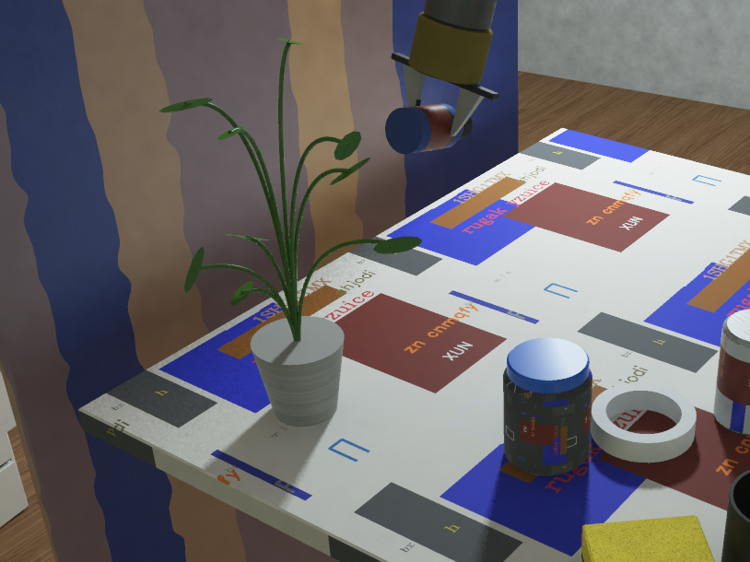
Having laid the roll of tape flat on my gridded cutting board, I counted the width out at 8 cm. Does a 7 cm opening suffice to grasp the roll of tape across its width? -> Nope.
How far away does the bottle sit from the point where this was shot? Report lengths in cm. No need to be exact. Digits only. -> 89
